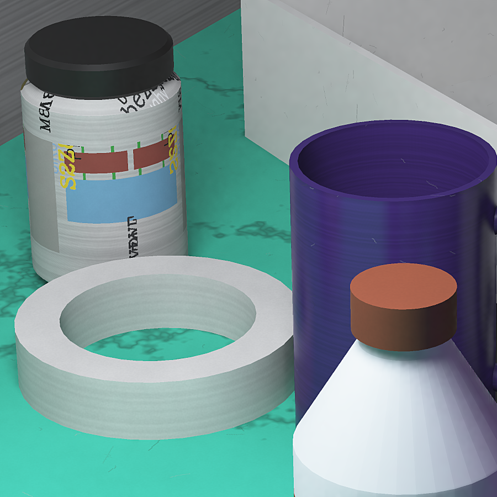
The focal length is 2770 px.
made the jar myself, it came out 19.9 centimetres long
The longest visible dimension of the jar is 19.9 centimetres.
